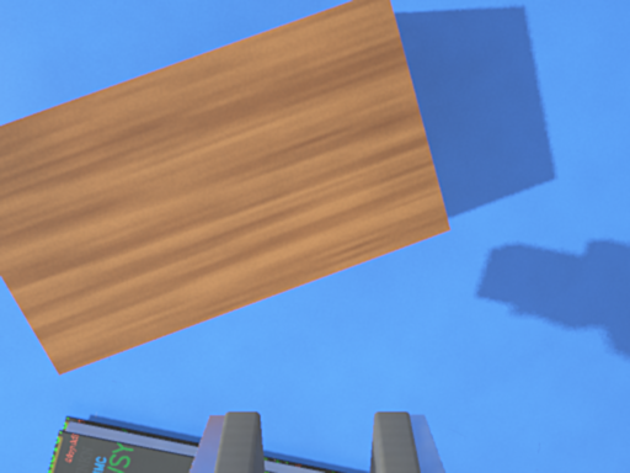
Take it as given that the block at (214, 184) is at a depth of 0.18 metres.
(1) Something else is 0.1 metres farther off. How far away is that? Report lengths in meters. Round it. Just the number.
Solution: 0.28
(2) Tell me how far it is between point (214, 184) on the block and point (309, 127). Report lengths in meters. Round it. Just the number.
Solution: 0.04
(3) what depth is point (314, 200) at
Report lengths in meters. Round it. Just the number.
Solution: 0.19
